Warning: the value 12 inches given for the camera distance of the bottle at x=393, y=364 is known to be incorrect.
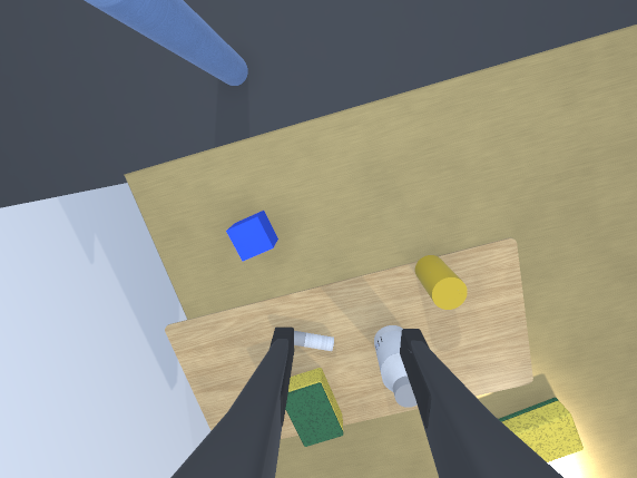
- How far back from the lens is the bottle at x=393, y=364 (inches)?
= 15.2
